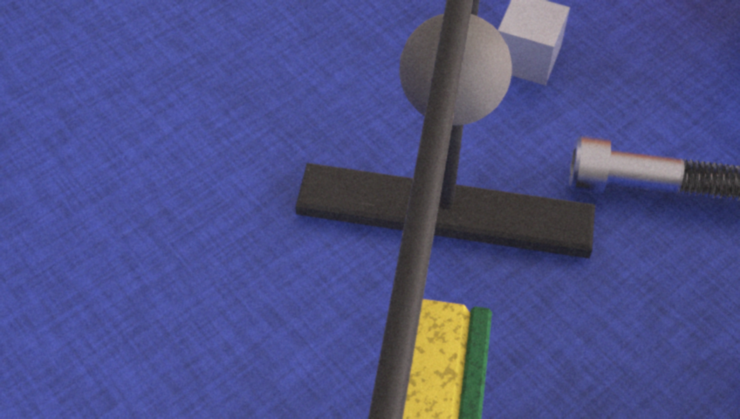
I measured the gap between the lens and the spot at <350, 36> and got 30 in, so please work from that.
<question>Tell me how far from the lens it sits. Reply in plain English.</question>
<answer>The camera is 30 in from the spot at <350, 36>.</answer>
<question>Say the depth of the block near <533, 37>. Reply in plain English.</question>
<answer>27.9 in.</answer>
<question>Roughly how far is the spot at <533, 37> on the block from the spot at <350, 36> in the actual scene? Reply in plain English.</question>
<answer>5.3 in</answer>
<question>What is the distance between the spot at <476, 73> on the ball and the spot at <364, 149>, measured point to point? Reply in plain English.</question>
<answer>I get 11.6 in.</answer>
